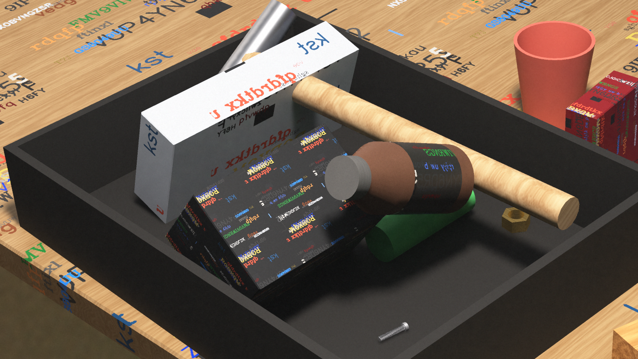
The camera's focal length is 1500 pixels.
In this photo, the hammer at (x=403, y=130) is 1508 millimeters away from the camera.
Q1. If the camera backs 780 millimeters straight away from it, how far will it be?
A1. 2288 millimeters

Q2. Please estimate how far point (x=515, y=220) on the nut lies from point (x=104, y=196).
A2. 451 millimeters

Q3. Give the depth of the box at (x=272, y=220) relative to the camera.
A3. 1401 millimeters

